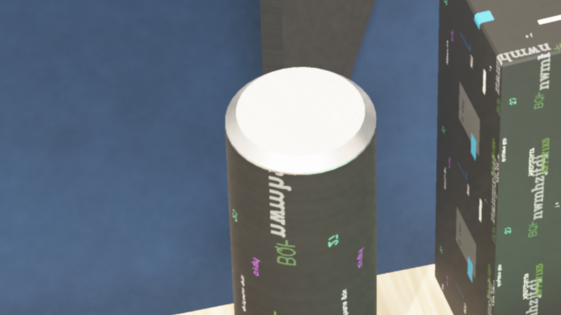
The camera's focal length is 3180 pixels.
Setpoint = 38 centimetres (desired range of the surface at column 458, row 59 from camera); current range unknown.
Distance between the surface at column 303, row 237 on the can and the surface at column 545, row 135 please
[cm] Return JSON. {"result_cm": 9.2}
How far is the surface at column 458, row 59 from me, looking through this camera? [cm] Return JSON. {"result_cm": 112.7}
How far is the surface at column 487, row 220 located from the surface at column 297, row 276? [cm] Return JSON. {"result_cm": 7.2}
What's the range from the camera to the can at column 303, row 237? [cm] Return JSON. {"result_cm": 111.6}
